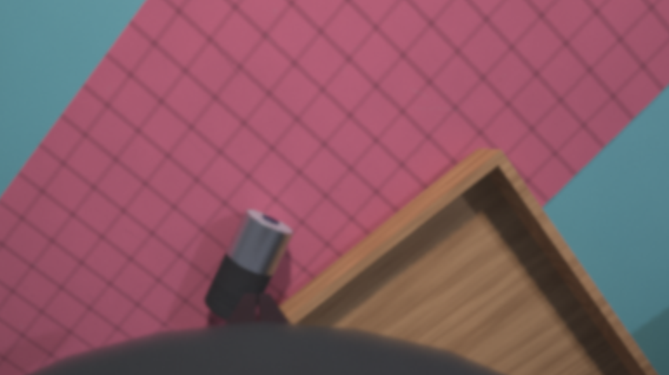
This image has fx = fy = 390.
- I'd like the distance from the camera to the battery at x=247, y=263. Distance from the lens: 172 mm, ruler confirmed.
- 172 mm.
